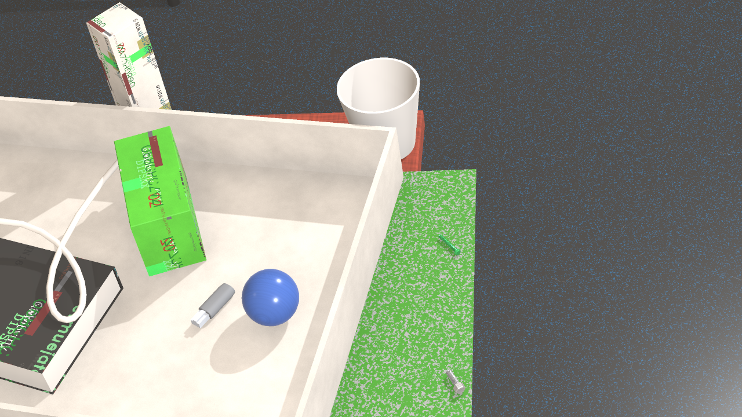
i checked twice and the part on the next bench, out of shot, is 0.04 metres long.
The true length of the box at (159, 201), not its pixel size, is 0.15 metres.
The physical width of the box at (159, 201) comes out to 0.07 metres.
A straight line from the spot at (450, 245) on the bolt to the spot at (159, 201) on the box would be 0.3 metres long.
